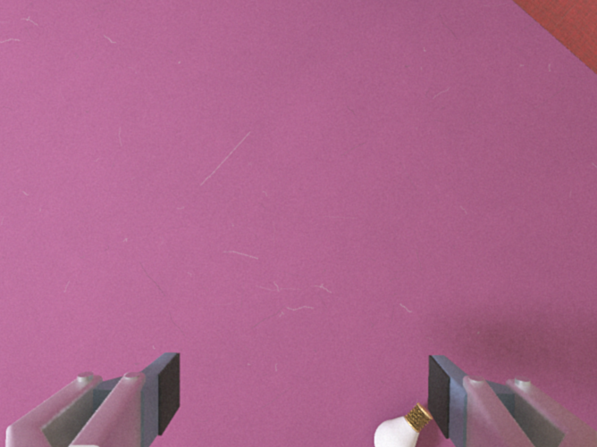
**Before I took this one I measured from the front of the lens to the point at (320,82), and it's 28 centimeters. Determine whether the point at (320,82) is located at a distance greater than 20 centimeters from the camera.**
yes

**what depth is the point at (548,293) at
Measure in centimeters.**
approximately 27 centimeters

